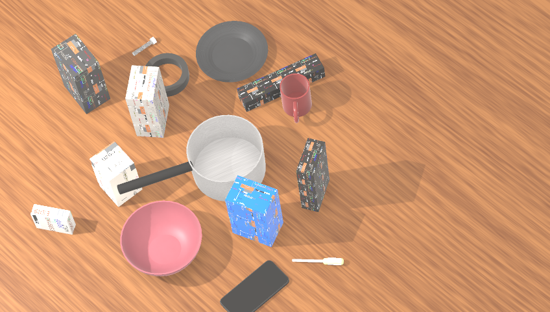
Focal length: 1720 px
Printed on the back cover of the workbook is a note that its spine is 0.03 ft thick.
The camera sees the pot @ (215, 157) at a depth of 12.8 ft.
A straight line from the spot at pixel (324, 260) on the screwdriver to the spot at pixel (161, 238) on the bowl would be 1.2 ft long.
